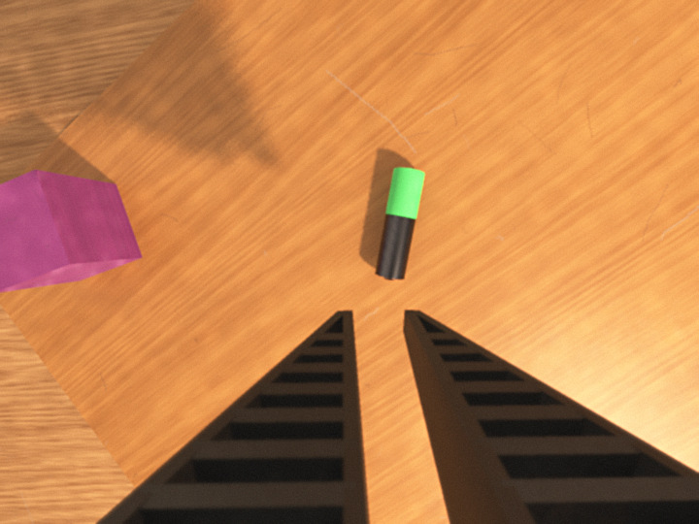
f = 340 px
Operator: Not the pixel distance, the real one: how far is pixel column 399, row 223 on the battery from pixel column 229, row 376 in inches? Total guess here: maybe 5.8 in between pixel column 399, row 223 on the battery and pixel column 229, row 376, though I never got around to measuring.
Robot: 4.8 in
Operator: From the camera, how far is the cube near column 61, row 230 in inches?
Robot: 5.7 in
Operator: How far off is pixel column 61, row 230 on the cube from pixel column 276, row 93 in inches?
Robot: 4.5 in
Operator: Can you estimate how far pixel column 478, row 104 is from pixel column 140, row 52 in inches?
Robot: 6.9 in
